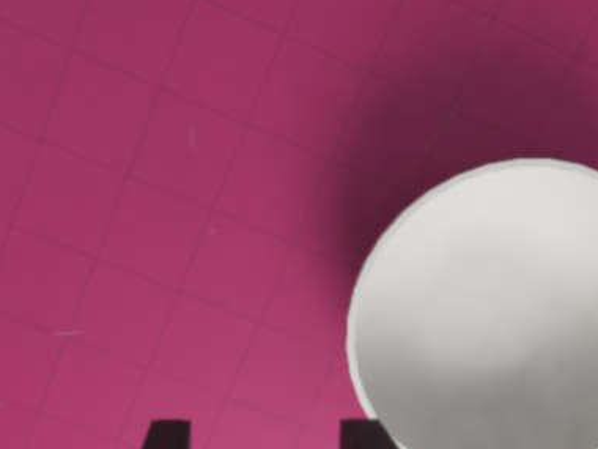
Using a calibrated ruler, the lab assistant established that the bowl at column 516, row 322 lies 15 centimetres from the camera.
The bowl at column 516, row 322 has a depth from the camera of 15 centimetres.
